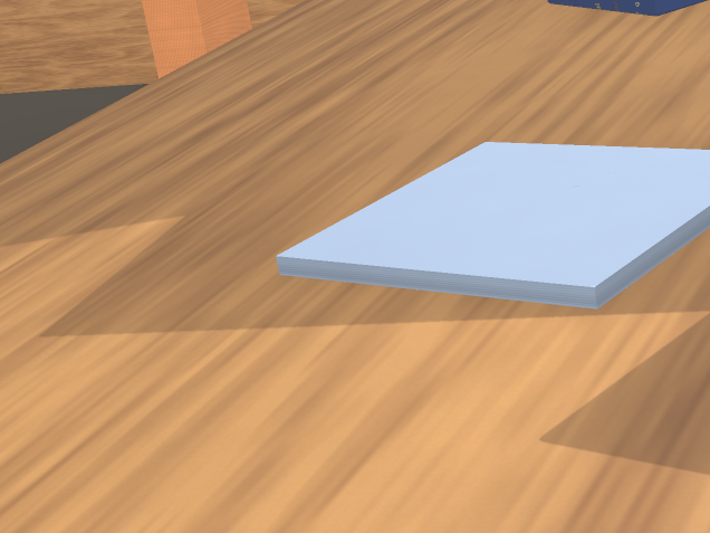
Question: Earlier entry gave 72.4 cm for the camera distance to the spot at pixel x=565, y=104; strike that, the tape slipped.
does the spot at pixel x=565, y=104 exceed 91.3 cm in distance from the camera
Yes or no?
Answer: No

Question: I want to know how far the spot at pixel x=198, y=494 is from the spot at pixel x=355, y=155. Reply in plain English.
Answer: Straight-line distance, the spot at pixel x=198, y=494 to the spot at pixel x=355, y=155: 23.9 cm.

